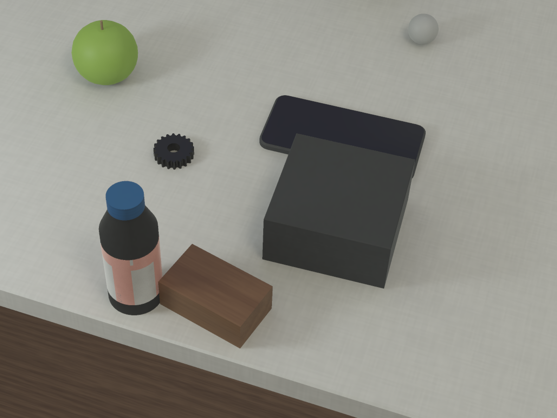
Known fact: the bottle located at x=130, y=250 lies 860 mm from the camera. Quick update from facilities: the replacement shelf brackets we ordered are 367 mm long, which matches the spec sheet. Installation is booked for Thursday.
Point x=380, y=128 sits 1072 mm from the camera.
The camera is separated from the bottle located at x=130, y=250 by 860 mm.
